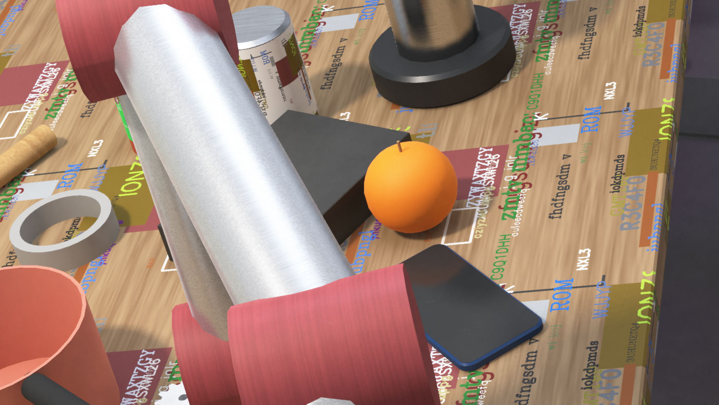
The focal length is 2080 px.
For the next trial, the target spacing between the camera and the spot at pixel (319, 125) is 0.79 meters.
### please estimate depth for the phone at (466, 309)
1.632 meters

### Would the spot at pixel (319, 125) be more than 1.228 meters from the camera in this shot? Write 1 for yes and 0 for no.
1

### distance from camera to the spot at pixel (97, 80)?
1.281 meters

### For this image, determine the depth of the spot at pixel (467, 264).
1.682 meters

